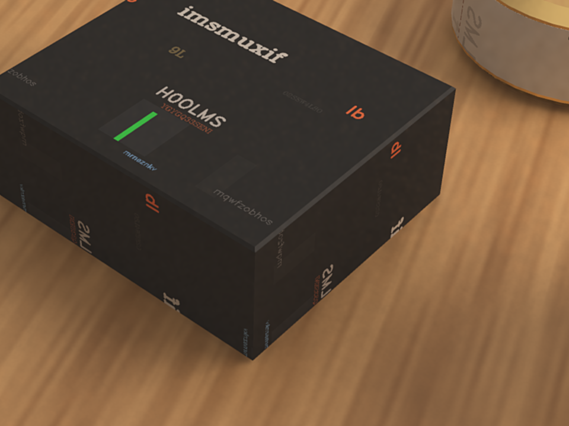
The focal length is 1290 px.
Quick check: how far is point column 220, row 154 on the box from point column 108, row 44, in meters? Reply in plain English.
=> As the crow flies, point column 220, row 154 on the box to point column 108, row 44 is 0.06 meters.
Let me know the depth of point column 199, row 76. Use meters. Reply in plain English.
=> The range from the camera to point column 199, row 76 is 0.34 meters.
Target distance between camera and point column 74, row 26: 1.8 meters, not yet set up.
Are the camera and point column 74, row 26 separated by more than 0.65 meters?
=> No
